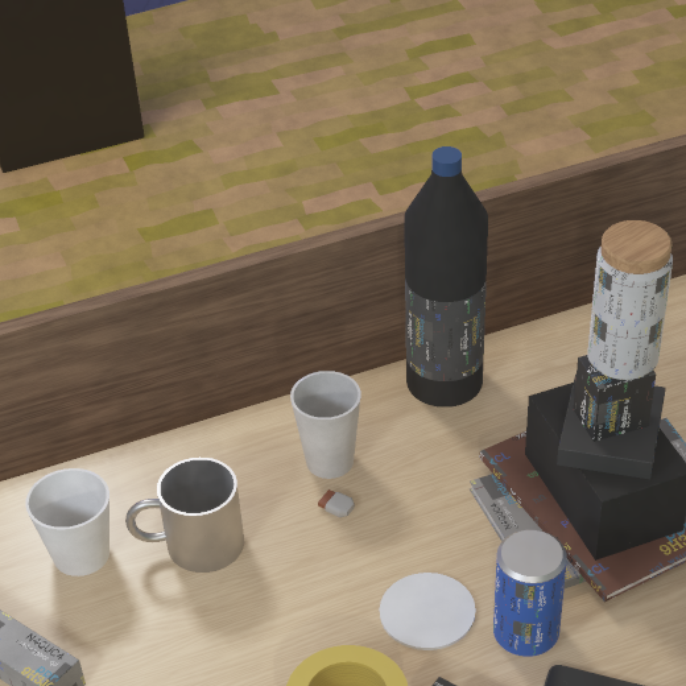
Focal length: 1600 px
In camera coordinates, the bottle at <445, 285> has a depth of 6 feet.
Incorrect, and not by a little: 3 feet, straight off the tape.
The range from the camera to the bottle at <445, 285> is 3 feet.
